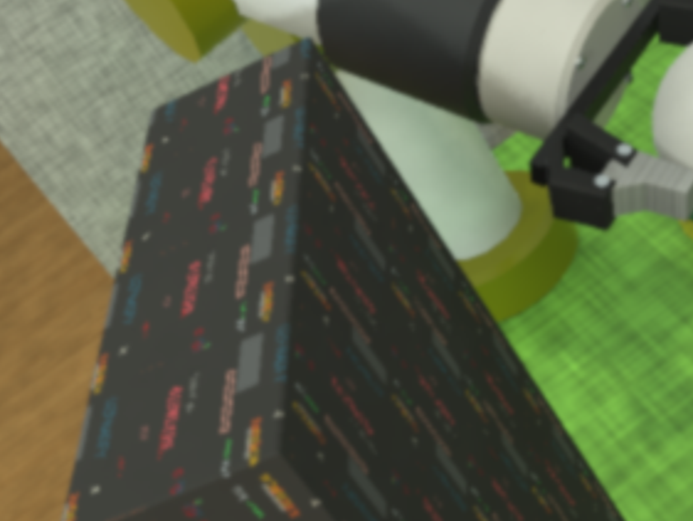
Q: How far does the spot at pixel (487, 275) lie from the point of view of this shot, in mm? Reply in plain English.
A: That's 841 mm.
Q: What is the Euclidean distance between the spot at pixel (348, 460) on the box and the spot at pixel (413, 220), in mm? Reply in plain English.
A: That's roughly 151 mm.
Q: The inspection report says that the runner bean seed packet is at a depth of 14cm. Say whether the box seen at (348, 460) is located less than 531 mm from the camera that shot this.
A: yes
